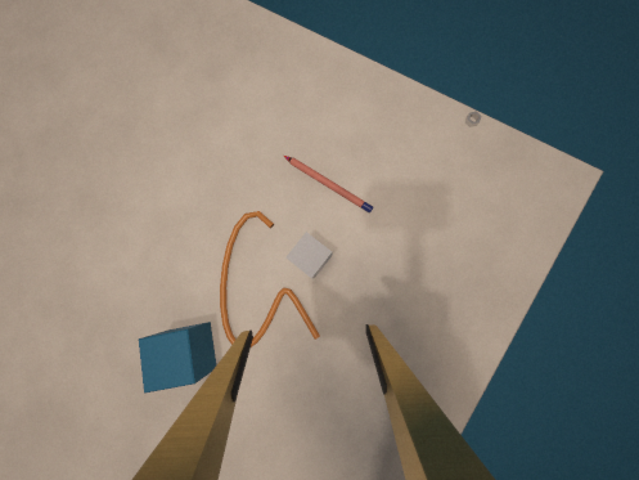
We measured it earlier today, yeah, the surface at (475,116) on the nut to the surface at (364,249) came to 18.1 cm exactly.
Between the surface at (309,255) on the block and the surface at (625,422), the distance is 125.9 cm.
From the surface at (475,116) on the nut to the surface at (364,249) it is 18.1 cm.
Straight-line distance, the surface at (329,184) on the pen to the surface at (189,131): 17.5 cm.
